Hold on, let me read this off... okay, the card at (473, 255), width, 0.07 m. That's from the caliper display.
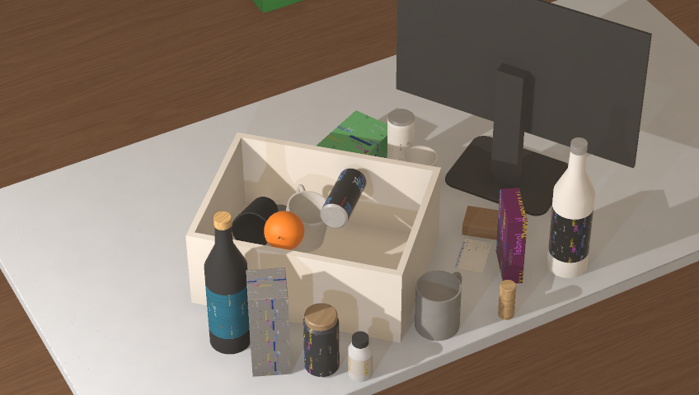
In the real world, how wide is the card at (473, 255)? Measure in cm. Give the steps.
Real size ~ 7.0 cm (your figure)
Answer: 7.0 cm
